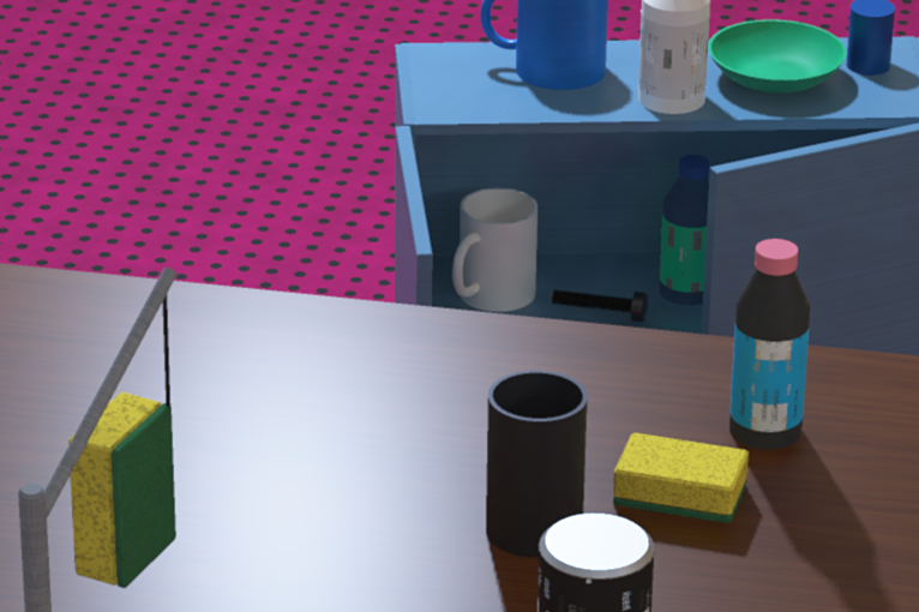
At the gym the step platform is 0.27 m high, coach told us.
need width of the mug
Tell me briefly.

Somewhere near 0.07 m.

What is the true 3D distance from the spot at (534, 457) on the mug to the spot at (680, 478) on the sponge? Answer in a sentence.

That's roughly 0.13 m.

